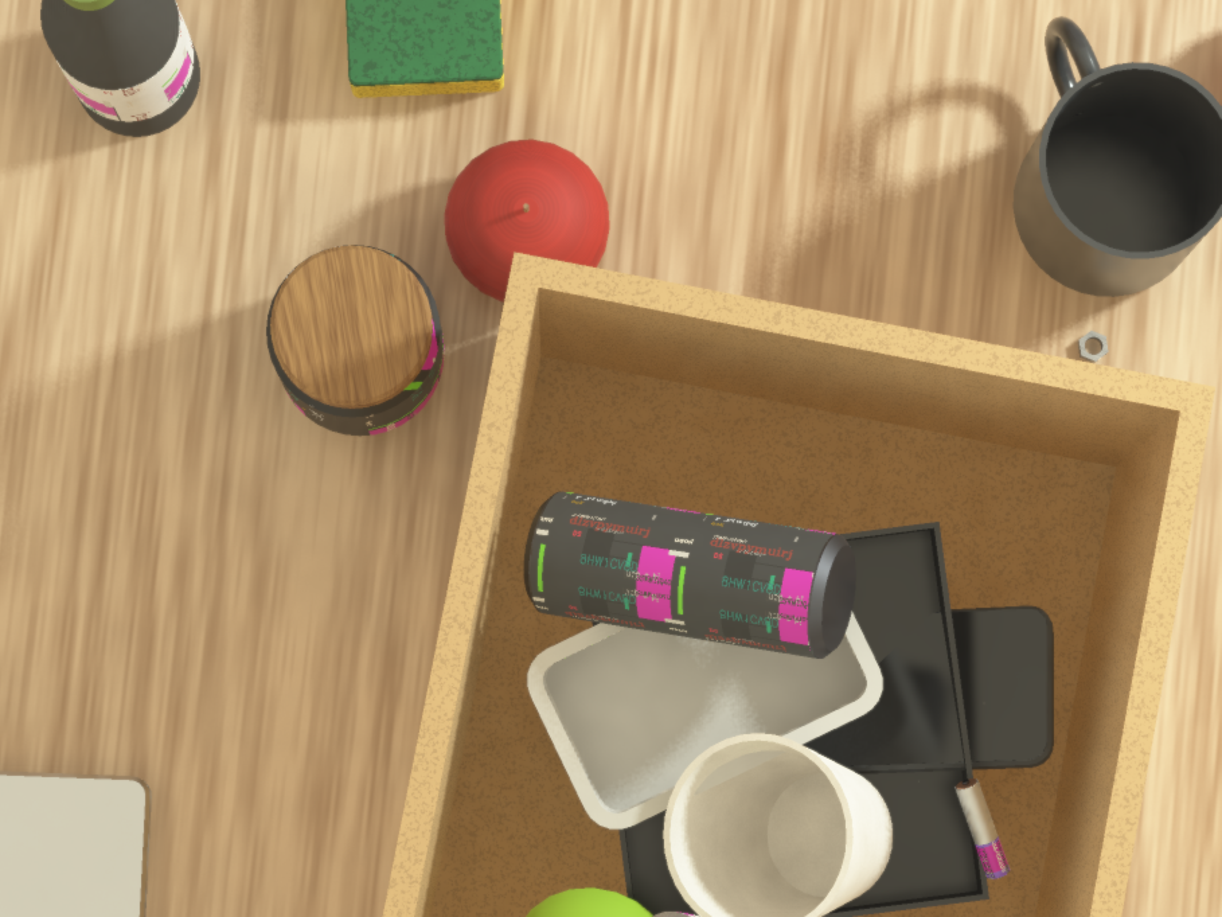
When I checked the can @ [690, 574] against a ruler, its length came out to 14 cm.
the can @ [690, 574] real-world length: 14 cm
